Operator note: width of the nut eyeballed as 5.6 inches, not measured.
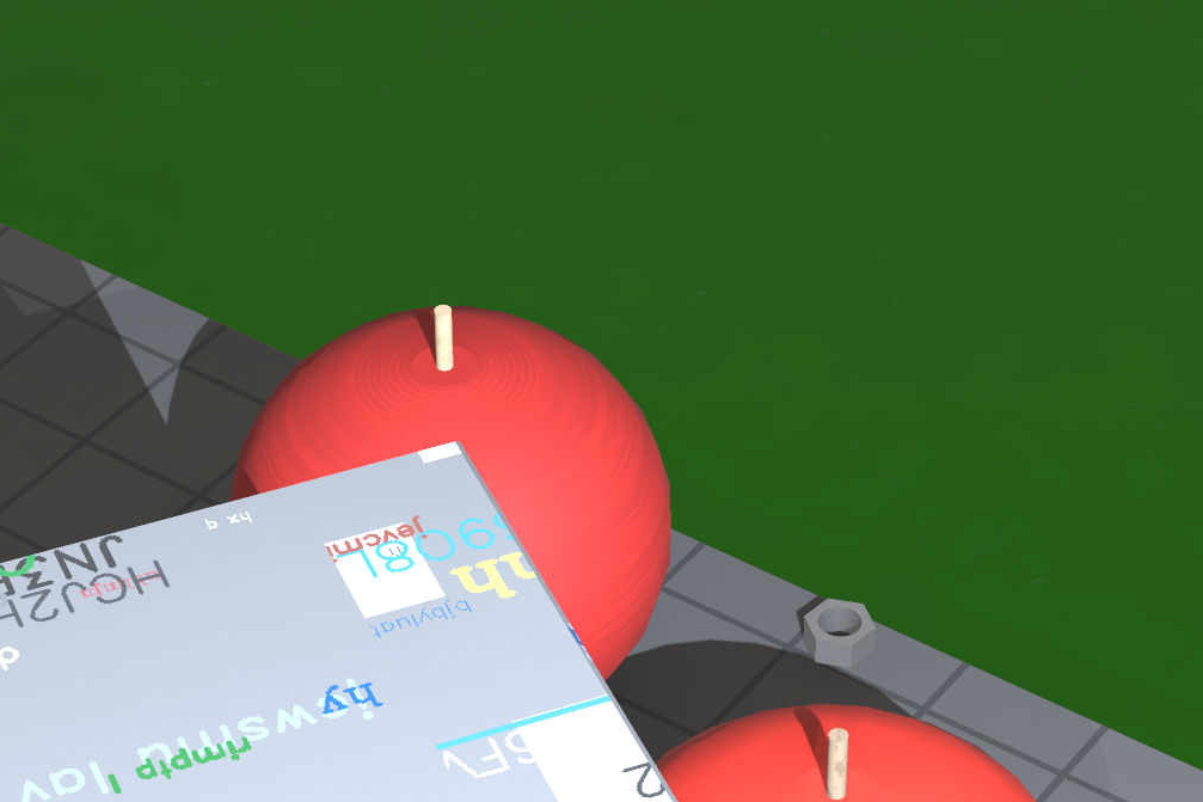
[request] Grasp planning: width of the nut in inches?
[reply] 0.4 inches
